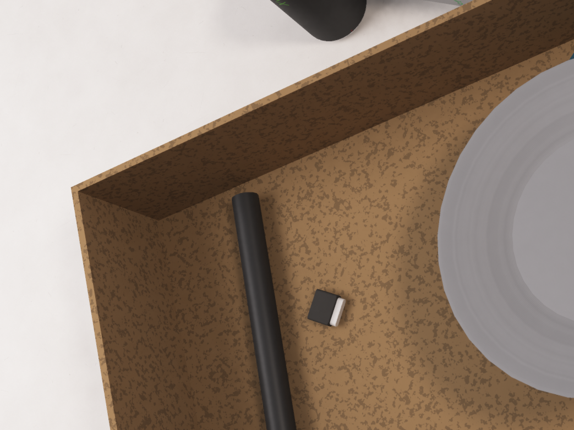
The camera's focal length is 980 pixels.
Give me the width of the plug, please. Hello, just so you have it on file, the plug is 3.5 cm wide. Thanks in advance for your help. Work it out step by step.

Actual size = 3.5 cm, as given
So the width is 3.5 cm.
